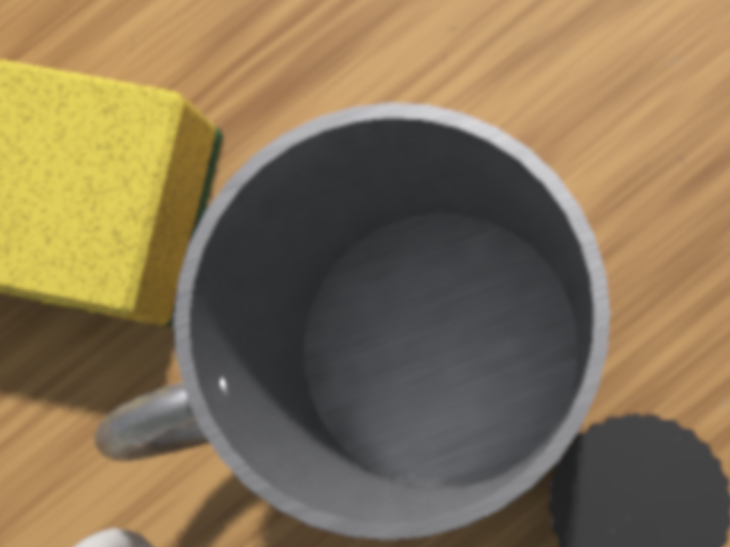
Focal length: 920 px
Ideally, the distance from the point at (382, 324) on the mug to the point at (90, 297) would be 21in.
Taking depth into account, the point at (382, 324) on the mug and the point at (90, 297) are 3.2in apart.
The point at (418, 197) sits 10.2in from the camera.
